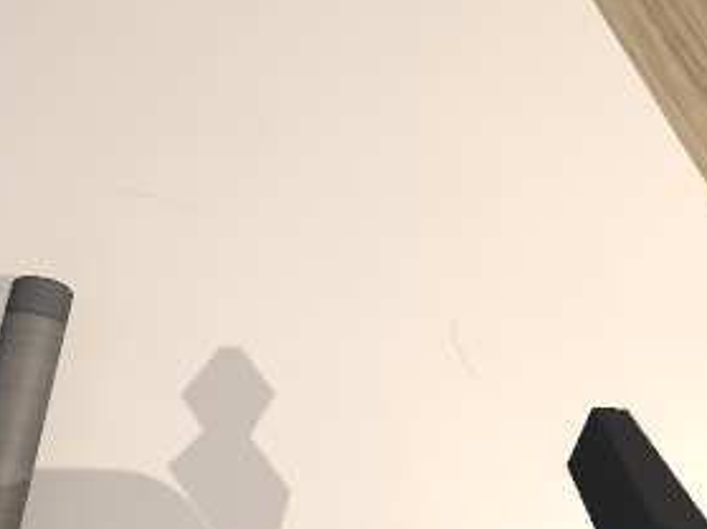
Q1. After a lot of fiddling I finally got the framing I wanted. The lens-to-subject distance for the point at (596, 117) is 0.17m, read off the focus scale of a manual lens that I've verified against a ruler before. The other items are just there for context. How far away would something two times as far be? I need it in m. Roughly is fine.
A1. 0.34

